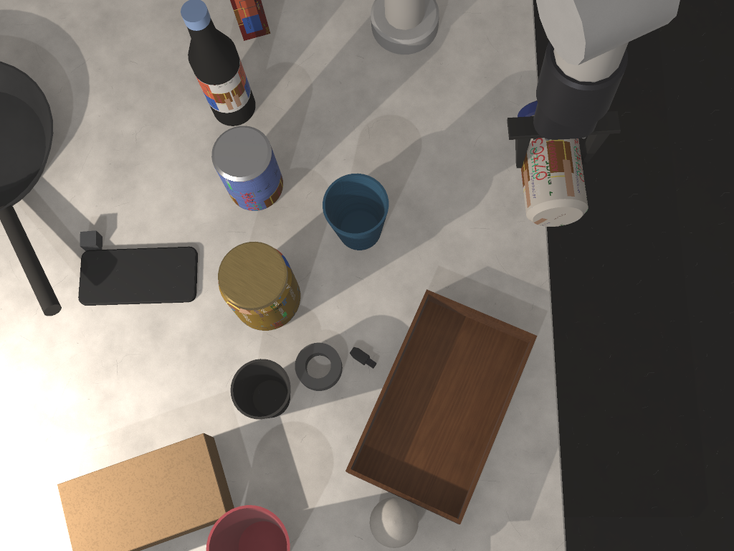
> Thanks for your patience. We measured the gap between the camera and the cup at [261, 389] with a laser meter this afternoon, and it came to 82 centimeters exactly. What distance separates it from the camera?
82 centimeters.
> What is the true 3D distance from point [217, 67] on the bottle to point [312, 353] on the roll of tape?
28.1 centimeters.
